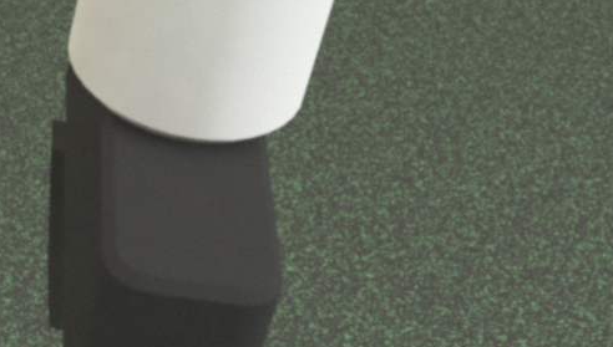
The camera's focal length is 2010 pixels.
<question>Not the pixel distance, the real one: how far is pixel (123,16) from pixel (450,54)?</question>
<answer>~1.399 m.</answer>
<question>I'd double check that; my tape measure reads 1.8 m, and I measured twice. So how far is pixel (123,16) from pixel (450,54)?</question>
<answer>1.8 m.</answer>
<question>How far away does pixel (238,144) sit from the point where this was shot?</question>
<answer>~0.448 m.</answer>
